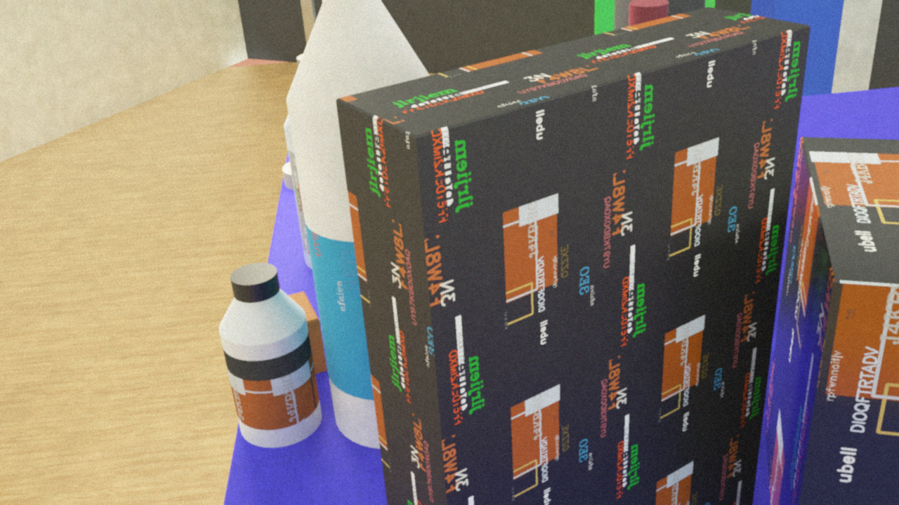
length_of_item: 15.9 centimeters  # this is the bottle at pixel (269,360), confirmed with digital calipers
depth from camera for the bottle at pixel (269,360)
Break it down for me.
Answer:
True size ~ 15.9 cm (as stated)
Endpoints: (250, 263), (286, 445)
Size in pixels = sqrt((286 - 250)**2 + (445 - 263)**2) = 186 px
Focal length ~ 890 px
Distance from the camera = focal length * true size / size in pixels = 890 * 15.9 / 186 = 76.1 cm
